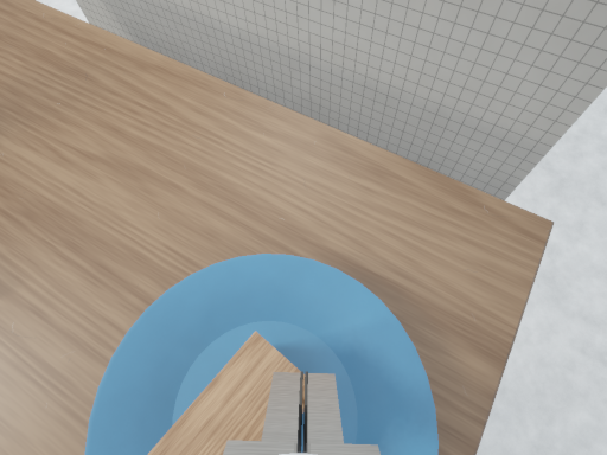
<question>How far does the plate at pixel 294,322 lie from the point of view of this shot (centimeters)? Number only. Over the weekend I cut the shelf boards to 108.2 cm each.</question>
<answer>25.5</answer>
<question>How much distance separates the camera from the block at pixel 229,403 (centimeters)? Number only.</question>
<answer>18.6</answer>
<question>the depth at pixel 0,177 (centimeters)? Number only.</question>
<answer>32.4</answer>
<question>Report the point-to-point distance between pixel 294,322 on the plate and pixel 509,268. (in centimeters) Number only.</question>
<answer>16.3</answer>
